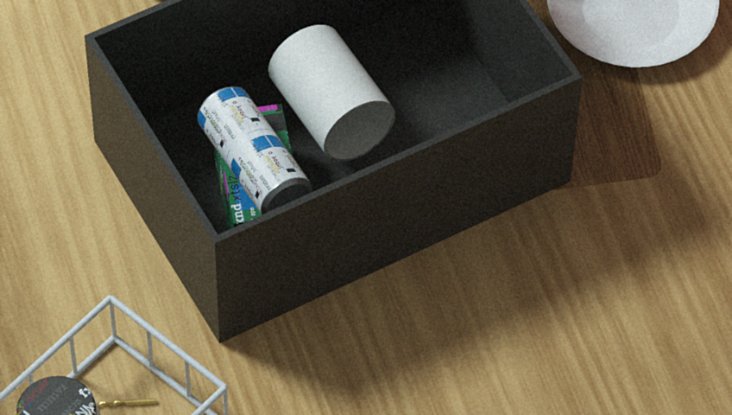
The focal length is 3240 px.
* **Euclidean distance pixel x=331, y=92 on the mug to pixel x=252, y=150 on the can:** 0.11 metres
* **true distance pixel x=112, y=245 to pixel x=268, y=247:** 0.21 metres
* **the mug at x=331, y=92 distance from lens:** 3.02 metres
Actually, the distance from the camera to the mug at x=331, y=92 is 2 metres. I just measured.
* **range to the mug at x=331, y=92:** 2 metres
